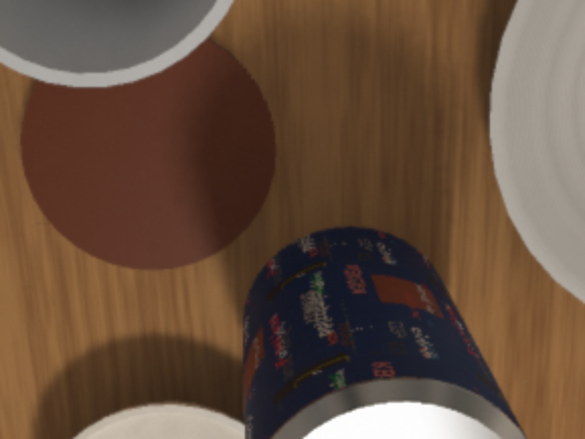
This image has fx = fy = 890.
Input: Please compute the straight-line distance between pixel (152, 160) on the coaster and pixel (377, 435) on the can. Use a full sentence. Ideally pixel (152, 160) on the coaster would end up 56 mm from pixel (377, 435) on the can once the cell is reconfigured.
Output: The 3D distance between pixel (152, 160) on the coaster and pixel (377, 435) on the can comes to 128 mm.
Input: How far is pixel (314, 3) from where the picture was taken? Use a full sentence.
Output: The distance between the lens and pixel (314, 3) is 286 mm.
